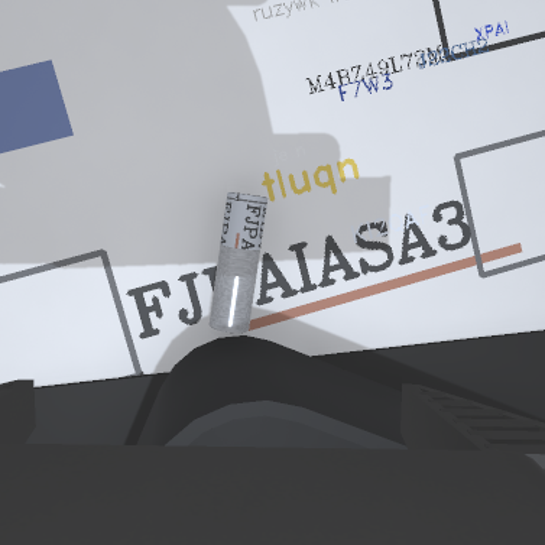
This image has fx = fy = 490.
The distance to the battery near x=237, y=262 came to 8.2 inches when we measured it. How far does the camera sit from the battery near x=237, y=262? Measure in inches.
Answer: 8.2 inches
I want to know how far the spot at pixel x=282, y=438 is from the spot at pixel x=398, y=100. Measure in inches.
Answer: Approximately 6.6 inches
